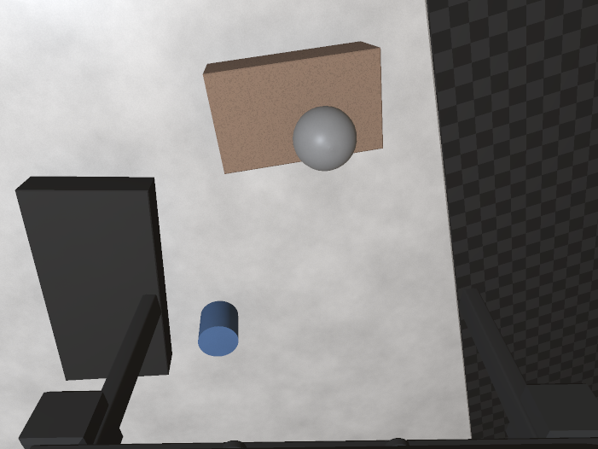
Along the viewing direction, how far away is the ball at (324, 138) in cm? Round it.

26

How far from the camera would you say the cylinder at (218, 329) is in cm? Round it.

39

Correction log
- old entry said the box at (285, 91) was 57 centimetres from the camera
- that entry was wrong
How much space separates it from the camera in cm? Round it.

29

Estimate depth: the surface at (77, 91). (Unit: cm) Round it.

32

